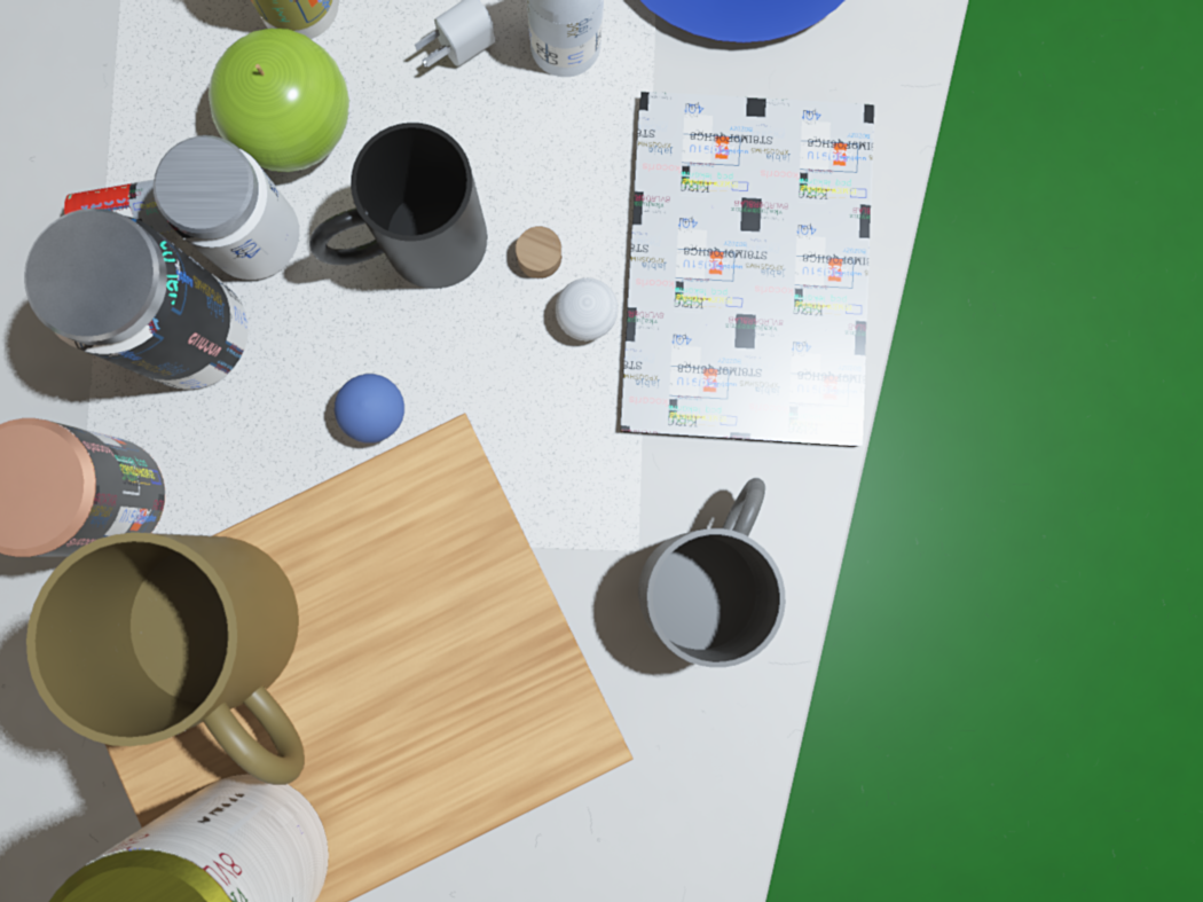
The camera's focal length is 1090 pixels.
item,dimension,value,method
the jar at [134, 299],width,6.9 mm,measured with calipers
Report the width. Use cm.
Roughly 6.9 cm. The 6.9 mm figure must have the wrong number or unit.
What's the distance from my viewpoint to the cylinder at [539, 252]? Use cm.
Approximately 67.7 cm.
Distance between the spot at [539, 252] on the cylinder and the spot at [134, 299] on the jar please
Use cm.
Approximately 24.4 cm.
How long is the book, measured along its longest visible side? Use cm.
Approximately 21.9 cm.
